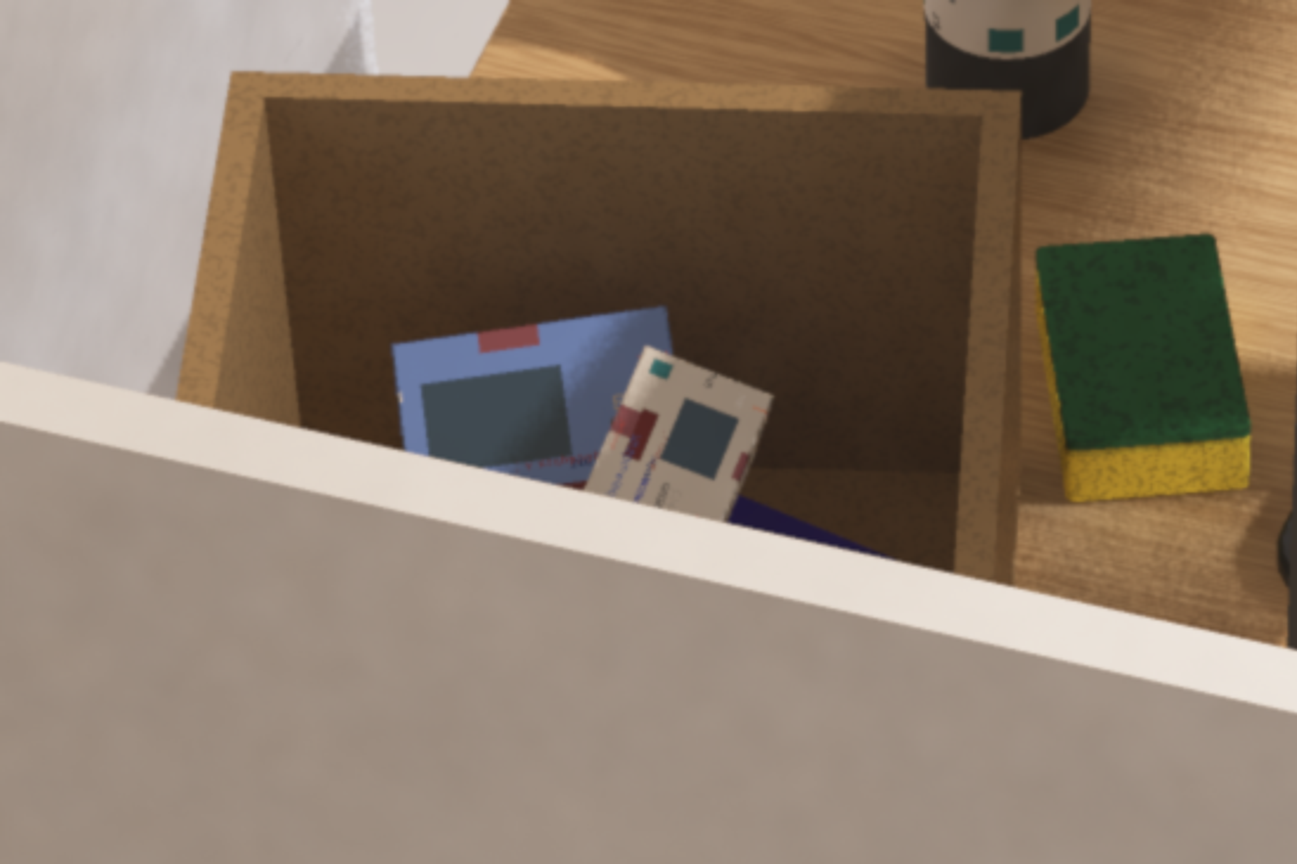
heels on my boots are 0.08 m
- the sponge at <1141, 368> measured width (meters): 0.07
